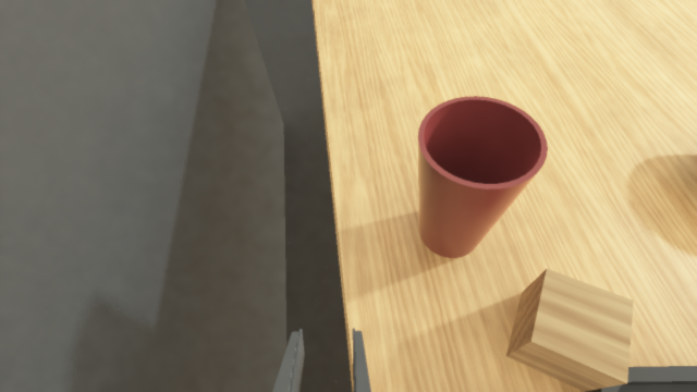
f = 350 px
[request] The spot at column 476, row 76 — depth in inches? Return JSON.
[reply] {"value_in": 14.5}
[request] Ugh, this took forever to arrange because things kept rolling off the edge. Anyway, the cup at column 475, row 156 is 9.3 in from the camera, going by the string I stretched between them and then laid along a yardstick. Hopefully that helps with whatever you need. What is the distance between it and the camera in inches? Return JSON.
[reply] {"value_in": 9.3}
